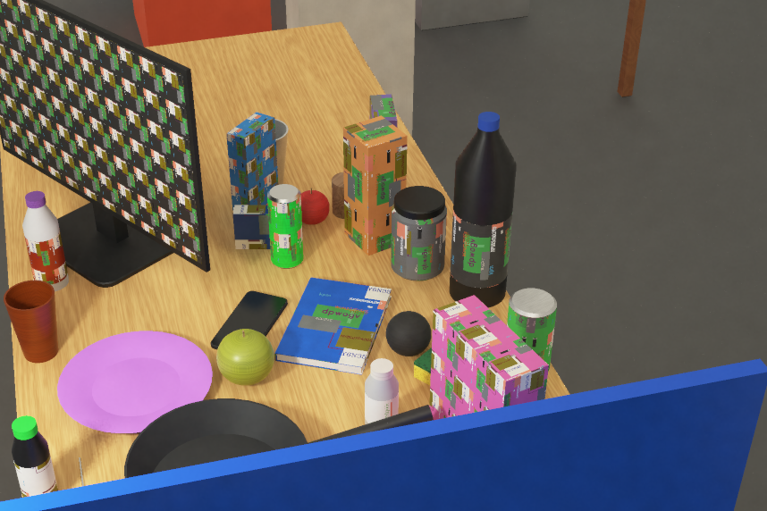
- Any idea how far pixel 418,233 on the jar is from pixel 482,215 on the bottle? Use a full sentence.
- A string stretched from pixel 418,233 on the jar to pixel 482,215 on the bottle would measure 0.13 m.
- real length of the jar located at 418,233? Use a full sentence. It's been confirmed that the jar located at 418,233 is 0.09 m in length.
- The span of the jar located at 418,233 along its longest direction is 0.09 m.
